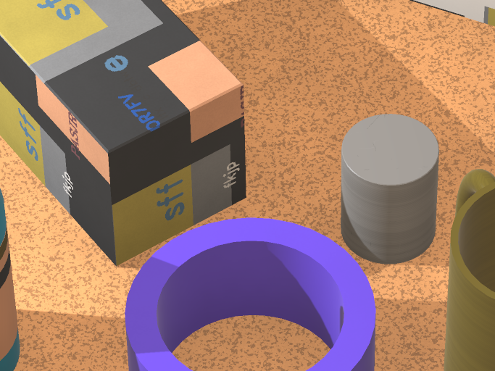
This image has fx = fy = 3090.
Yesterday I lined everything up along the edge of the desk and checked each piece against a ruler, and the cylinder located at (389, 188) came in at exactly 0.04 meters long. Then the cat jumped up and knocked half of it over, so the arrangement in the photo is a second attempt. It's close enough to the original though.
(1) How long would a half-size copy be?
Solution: That comes to 0.02 meters.
